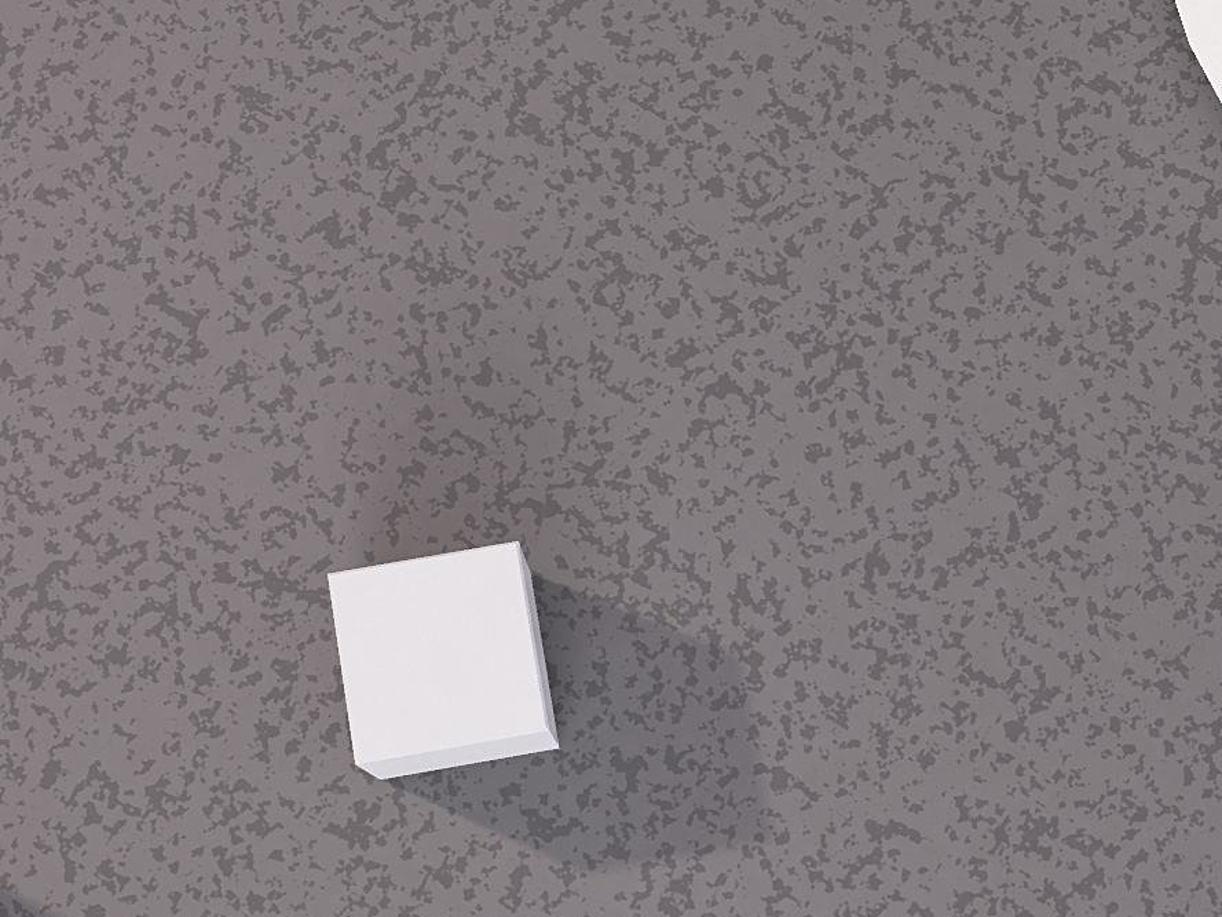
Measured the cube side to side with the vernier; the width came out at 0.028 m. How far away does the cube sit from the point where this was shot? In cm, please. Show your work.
True span ≈ 2.8 cm (as stated)
Endpoints: (342, 678), (540, 645)
Apparent span = √((540 - 342)² + (678 - 645)²) = 201 px
Focal length ≈ 2250 px
Depth = focal length × true span / apparent span = 2250 × 2.8 / 201 = 31.3 cm
